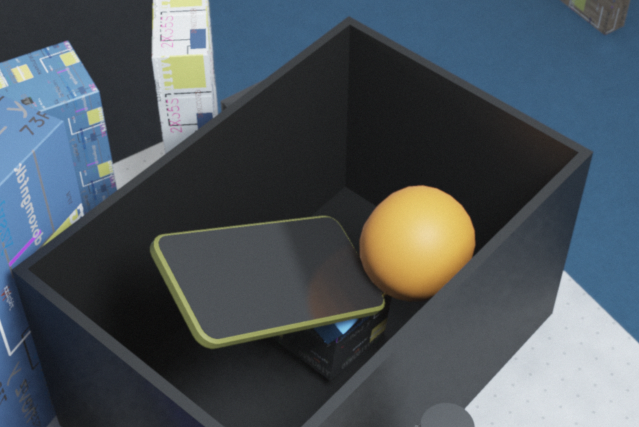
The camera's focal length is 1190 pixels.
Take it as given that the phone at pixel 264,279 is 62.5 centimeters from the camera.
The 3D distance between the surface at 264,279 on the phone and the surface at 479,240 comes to 19 centimeters.
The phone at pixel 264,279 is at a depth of 62.5 centimeters.
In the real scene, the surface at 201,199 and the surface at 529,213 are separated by 19.2 centimeters, point to point.
